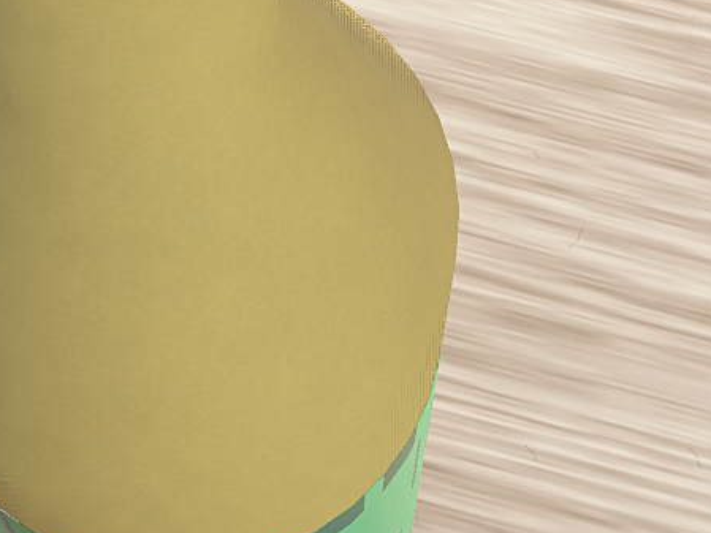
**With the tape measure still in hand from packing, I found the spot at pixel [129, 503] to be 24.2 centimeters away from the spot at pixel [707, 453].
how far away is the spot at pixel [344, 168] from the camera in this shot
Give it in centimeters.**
It's 25.4 centimeters away.

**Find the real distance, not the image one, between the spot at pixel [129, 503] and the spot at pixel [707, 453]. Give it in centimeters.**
I get 24.2 centimeters.

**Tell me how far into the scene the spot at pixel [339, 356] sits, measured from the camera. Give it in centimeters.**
The depth is 26.8 centimeters.

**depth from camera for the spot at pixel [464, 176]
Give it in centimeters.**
The camera is 51.6 centimeters from the spot at pixel [464, 176].

